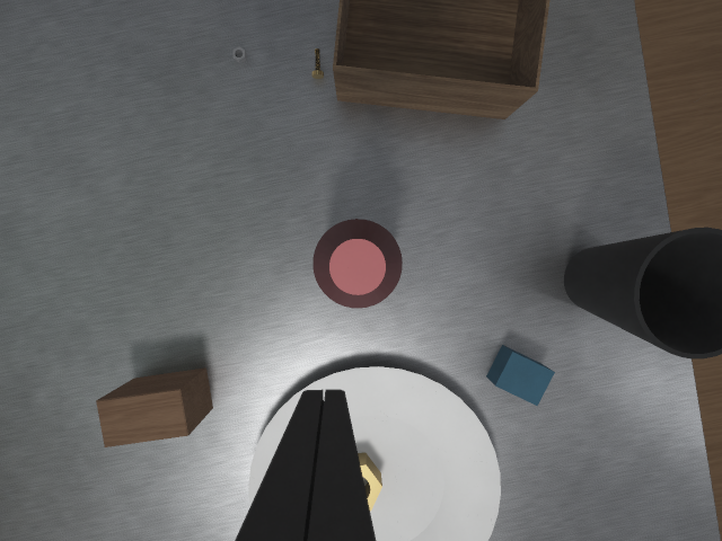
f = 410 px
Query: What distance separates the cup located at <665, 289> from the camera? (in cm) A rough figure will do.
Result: 31
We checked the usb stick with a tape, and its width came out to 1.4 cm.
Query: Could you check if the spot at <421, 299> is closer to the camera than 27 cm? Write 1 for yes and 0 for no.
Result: 0
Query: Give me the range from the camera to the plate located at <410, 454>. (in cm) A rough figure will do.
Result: 35
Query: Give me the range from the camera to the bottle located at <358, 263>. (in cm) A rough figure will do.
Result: 22
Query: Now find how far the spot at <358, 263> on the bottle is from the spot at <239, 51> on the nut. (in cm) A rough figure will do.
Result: 23
